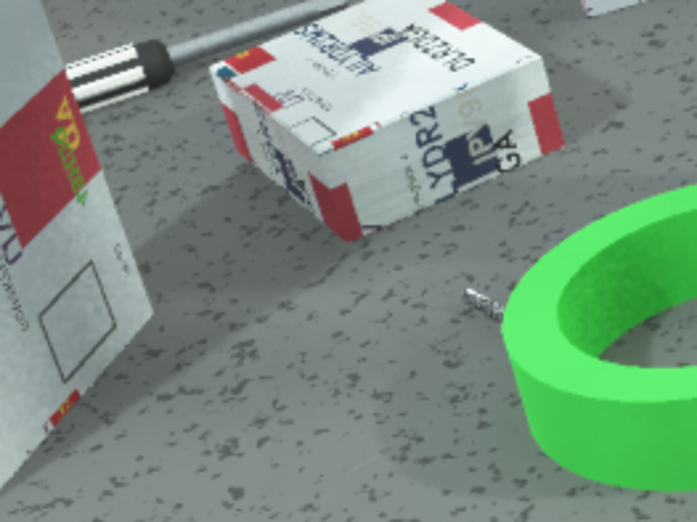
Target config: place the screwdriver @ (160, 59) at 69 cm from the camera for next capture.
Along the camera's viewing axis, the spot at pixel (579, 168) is 74 cm out.
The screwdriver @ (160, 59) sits 87 cm from the camera.
